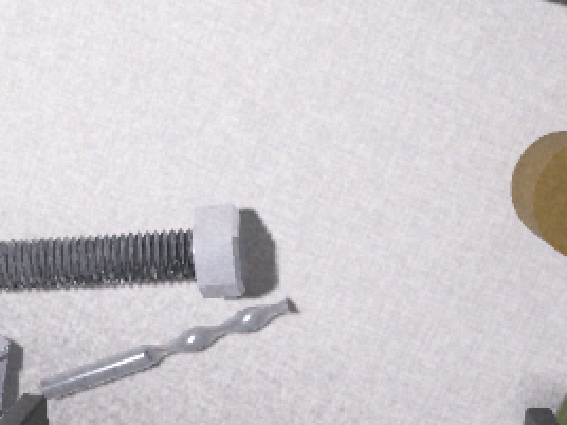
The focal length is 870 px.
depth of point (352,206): 342 millimetres
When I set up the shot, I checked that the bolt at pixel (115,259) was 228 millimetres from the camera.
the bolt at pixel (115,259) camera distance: 228 millimetres
